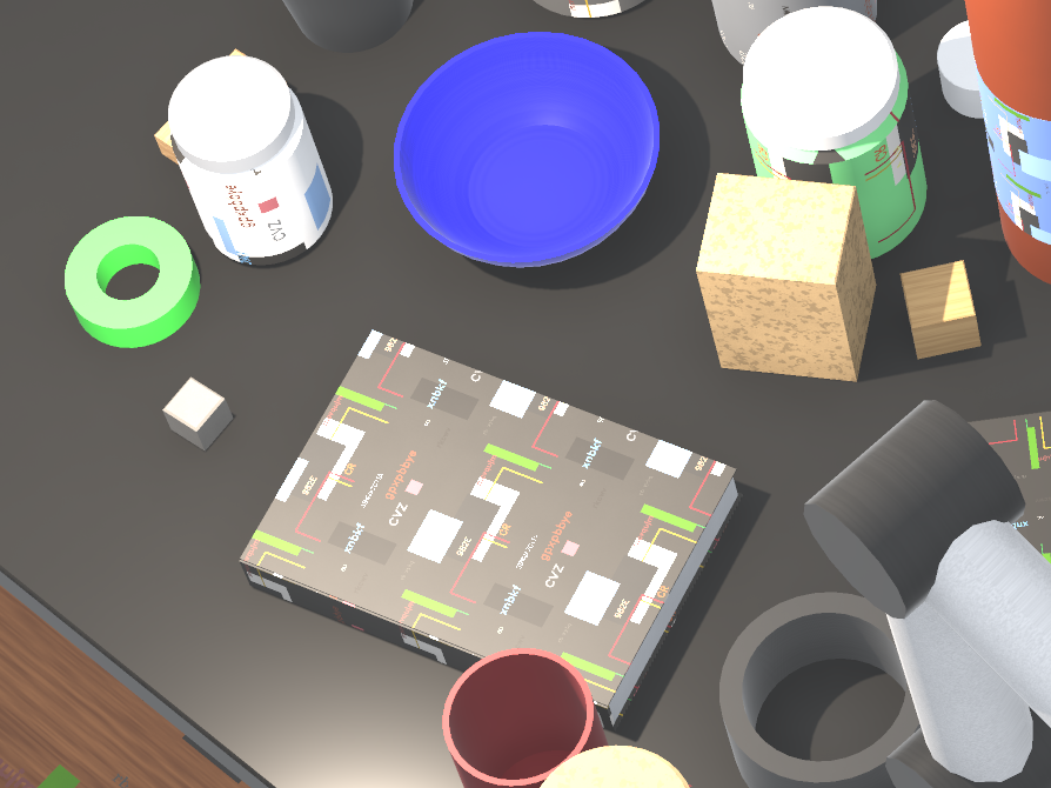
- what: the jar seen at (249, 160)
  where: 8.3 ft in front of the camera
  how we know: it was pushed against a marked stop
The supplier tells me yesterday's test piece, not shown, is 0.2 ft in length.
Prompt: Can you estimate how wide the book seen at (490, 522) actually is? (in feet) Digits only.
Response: 0.4

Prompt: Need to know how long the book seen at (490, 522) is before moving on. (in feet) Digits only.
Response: 0.6

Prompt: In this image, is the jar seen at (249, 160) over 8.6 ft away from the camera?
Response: No.

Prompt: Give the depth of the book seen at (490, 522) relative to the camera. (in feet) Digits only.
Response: 8.2

